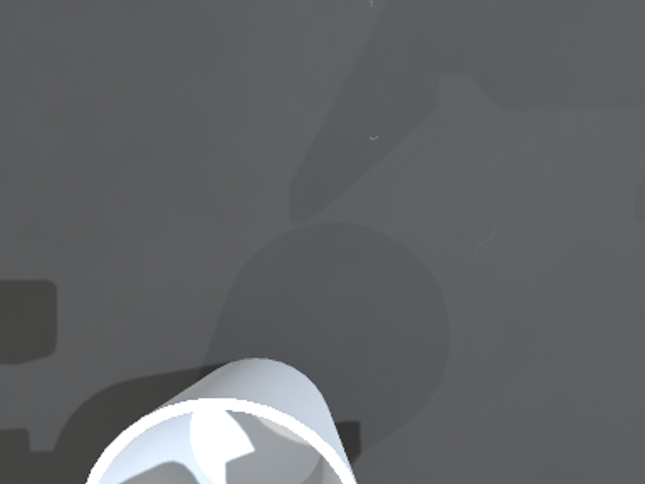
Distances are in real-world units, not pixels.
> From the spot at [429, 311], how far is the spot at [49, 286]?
13.9 cm
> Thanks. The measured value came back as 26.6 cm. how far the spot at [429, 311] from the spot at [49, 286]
26.6 cm
